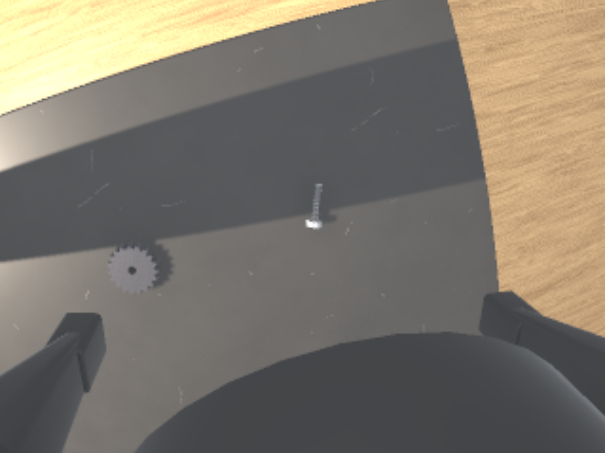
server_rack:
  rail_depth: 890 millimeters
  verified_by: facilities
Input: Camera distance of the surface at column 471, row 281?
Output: About 423 millimeters.
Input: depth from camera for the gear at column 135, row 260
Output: About 373 millimeters.
